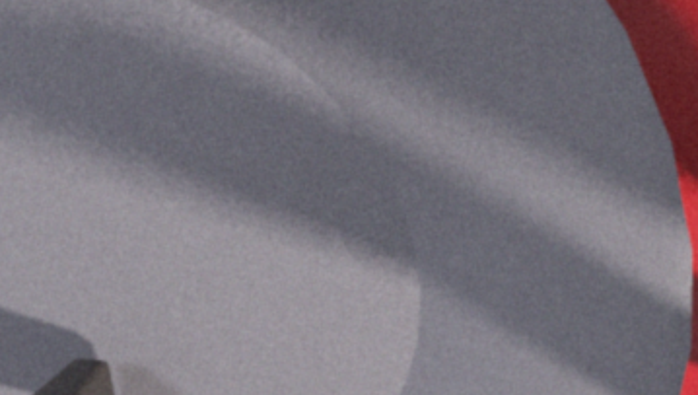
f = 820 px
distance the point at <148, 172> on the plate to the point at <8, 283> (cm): 2.8
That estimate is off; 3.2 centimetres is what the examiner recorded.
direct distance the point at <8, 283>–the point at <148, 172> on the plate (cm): 3.2
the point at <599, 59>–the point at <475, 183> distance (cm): 2.7
